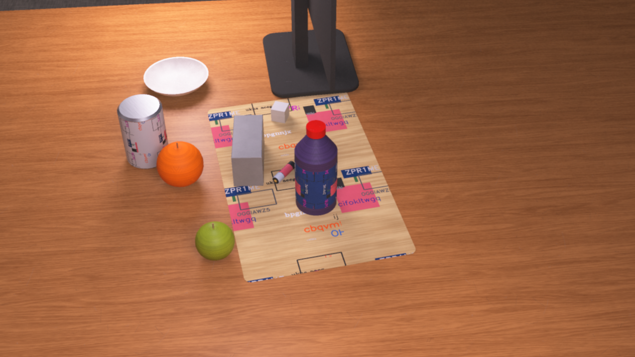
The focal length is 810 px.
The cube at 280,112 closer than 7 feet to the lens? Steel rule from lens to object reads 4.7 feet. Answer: Yes.
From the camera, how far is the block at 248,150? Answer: It's 4.2 feet away.
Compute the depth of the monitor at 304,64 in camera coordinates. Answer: The depth is 5.1 feet.
